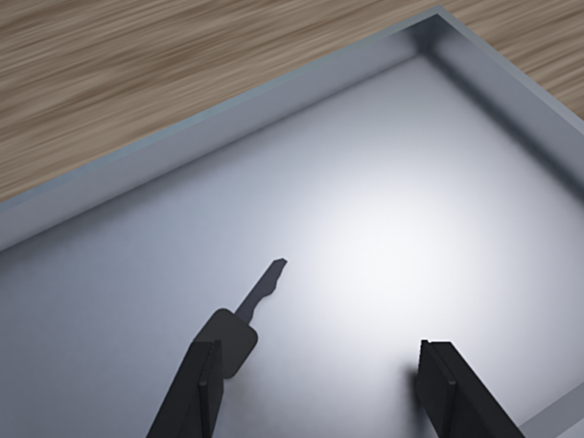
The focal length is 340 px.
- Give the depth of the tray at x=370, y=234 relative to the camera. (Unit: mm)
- 143 mm.
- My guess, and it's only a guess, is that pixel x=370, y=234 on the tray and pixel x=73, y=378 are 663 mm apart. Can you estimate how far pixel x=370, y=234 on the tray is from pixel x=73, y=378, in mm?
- 127 mm.
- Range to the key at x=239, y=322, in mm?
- 130 mm.
